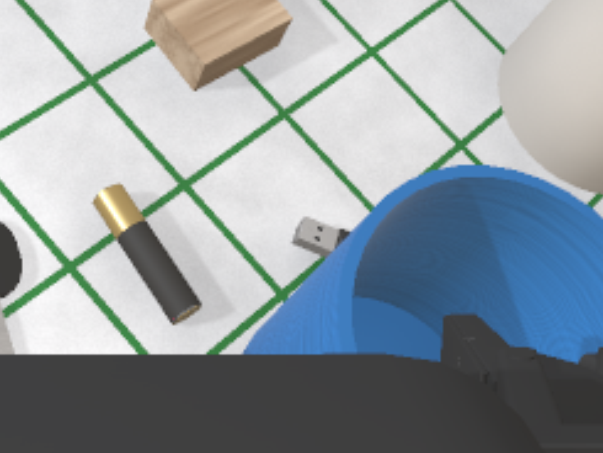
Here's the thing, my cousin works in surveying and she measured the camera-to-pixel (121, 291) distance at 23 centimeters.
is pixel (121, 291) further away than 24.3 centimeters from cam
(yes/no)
no
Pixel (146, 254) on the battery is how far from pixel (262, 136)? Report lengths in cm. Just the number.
5.8
